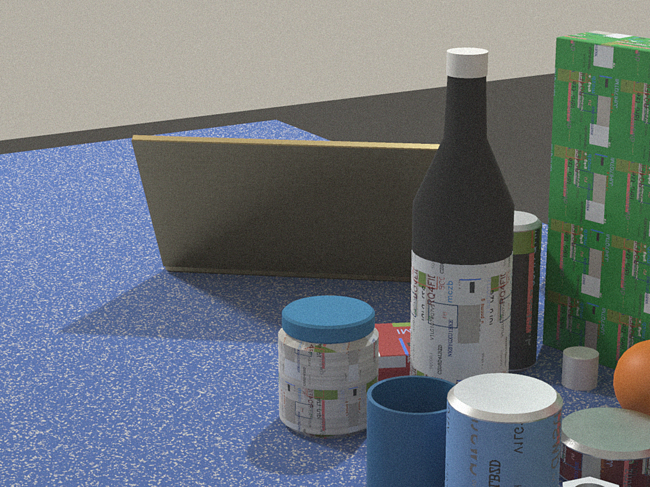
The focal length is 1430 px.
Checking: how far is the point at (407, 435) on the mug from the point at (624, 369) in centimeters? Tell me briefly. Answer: Straight line: 23.7 cm.
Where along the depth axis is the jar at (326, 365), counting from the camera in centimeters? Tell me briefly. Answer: Approximately 108.7 cm.
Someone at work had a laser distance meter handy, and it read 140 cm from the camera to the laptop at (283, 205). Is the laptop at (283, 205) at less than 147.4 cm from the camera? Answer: Yes.
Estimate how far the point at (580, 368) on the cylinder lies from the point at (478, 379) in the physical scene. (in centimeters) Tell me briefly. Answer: It comes to 27.7 cm.
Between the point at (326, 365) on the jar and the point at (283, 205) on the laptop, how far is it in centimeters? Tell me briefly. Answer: 34.6 cm
